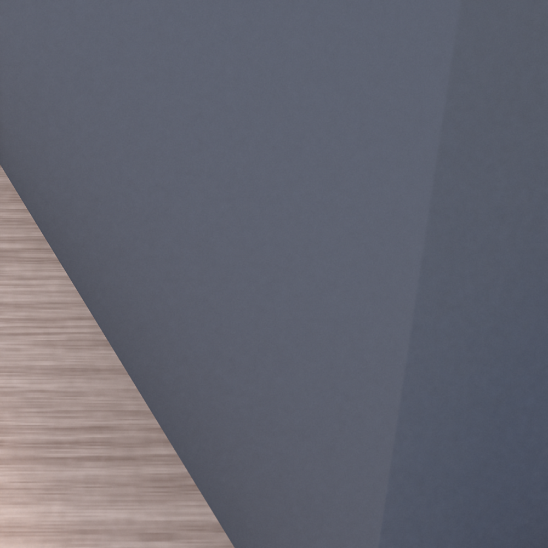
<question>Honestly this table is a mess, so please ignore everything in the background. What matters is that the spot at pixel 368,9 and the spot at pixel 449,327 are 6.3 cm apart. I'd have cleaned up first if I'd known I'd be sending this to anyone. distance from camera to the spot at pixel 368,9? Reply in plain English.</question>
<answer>That's 19.2 cm.</answer>
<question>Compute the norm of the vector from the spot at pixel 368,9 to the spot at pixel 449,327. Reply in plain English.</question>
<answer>I'll go with the given 6.3 cm.</answer>
